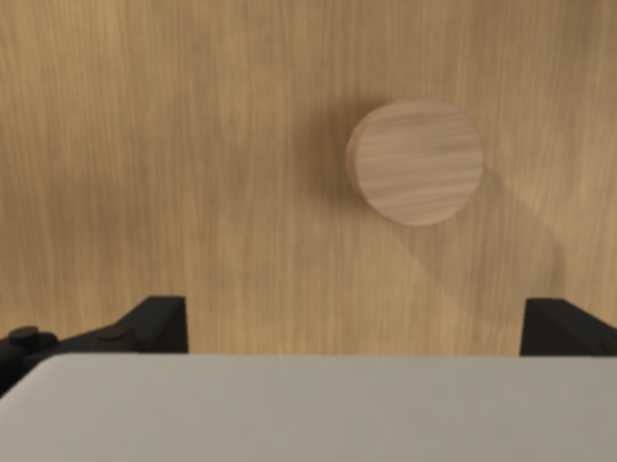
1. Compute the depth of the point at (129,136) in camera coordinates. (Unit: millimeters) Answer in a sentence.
The scene depth at the point at (129,136) is 228 mm.
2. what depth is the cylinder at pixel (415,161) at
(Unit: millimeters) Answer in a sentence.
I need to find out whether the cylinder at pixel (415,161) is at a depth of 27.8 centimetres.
The range from the camera to the cylinder at pixel (415,161) is 195 mm.
